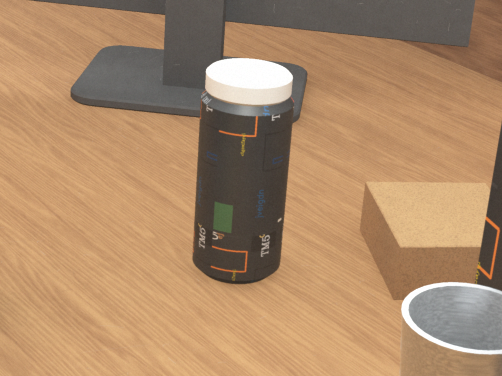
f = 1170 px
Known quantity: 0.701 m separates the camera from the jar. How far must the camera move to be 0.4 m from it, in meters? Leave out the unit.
0.301

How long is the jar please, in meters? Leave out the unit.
0.14

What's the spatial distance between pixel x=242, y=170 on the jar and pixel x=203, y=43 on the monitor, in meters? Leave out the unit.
0.349

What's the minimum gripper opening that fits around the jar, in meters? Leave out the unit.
0.055

